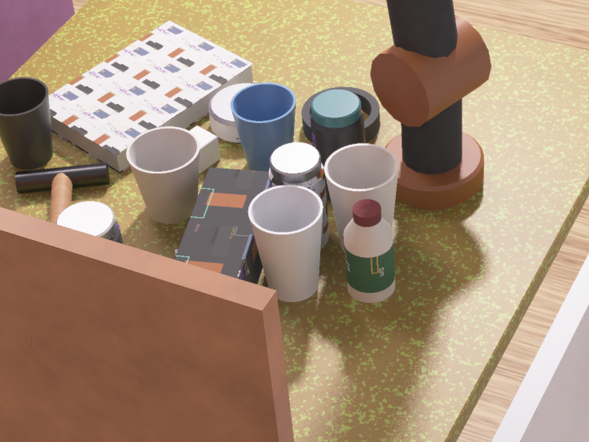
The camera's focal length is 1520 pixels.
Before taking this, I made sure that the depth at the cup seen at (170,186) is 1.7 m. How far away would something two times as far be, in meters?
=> It works out to 3.4 m.
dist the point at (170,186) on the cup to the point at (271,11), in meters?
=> Straight line: 0.45 m.
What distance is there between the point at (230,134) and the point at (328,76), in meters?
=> 0.18 m
